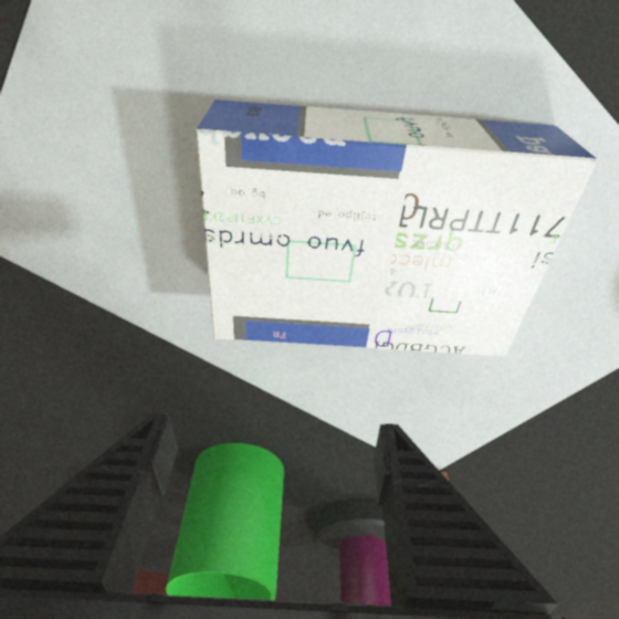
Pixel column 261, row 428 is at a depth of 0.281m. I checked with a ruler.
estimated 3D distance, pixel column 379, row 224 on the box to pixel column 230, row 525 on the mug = 0.186m
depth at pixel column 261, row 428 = 0.281m
